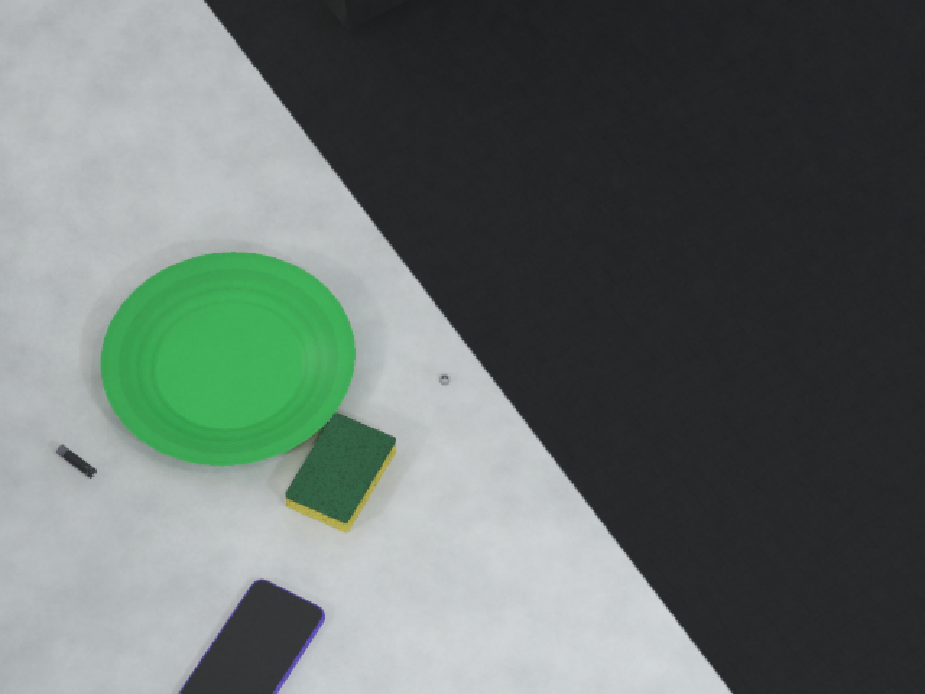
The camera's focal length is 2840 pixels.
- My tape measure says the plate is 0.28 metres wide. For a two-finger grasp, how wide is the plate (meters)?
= 0.28
